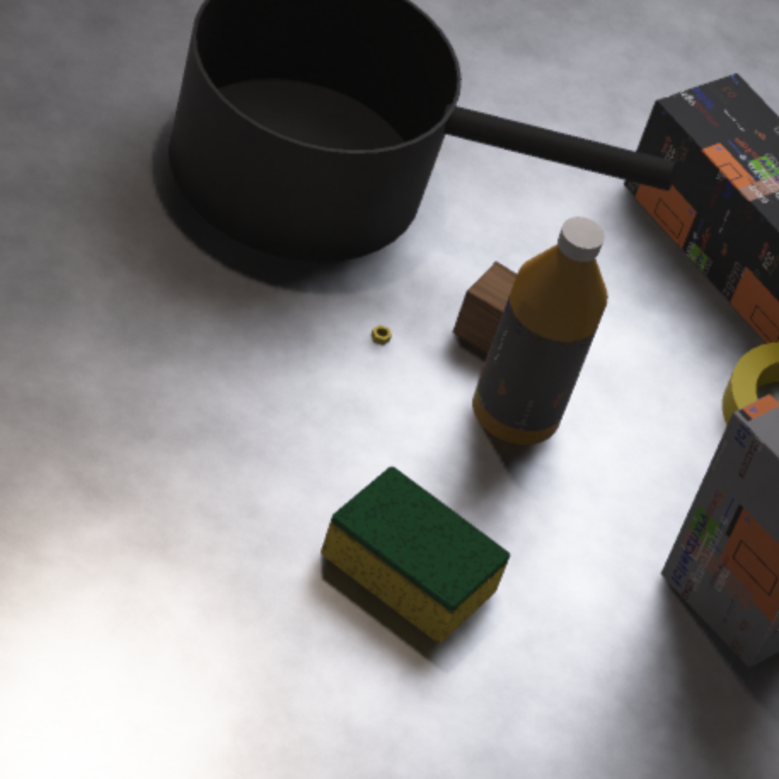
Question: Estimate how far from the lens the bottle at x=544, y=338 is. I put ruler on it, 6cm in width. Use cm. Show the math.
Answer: Physical size ≈ 6.0 cm (as stated)
Endpoints: (504, 314), (590, 345)
Apparent size = √((590 − 504)² + (345 − 314)²) = 91 px
Focal length ≈ 3210 px
Distance = focal length × physical size / apparent size = 3210 × 6.0 / 91 = 211.6 cm
